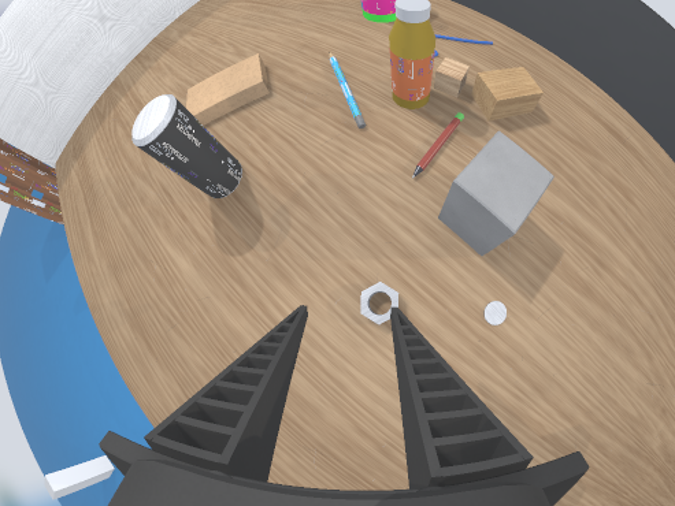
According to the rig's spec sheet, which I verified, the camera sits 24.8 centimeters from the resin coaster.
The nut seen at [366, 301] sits 24.2 centimeters from the camera.
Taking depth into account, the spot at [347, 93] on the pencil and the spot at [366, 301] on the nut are 23.5 centimeters apart.
